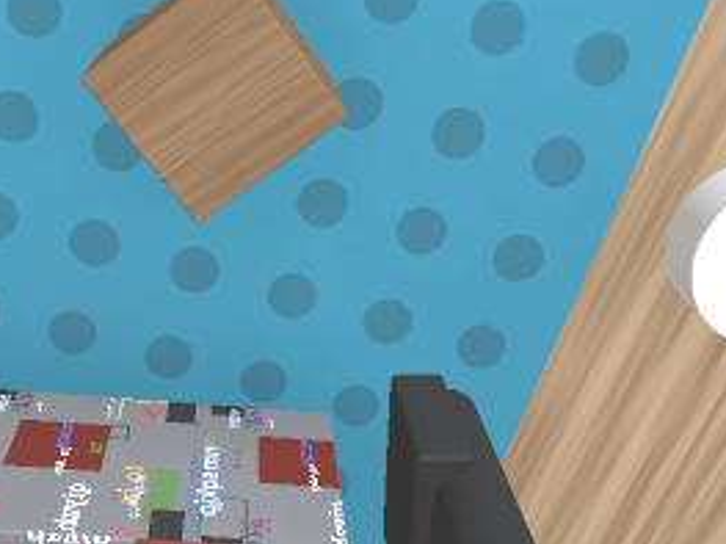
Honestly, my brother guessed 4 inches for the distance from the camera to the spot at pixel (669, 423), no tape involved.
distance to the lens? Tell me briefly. Seen from the camera, the spot at pixel (669, 423) lies at a depth of 16 inches.
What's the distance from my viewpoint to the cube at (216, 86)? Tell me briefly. The cube at (216, 86) has a depth from the camera of 11 inches.
